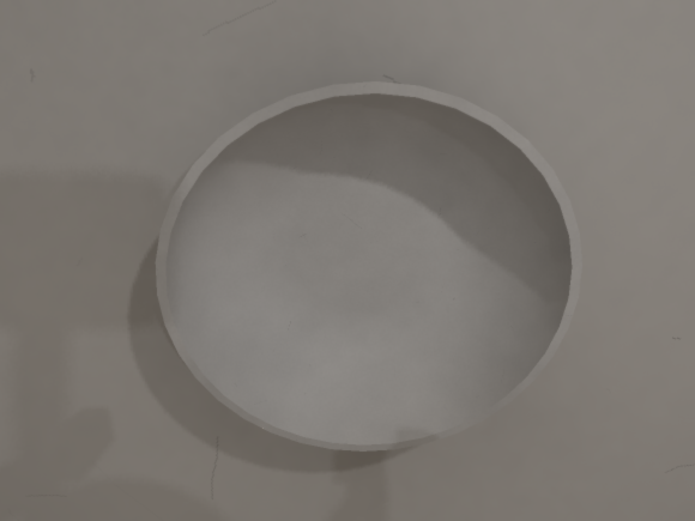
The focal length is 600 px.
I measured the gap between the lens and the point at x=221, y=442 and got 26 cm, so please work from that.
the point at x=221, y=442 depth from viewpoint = 26 cm.
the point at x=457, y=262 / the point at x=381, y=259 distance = 2.7 cm.
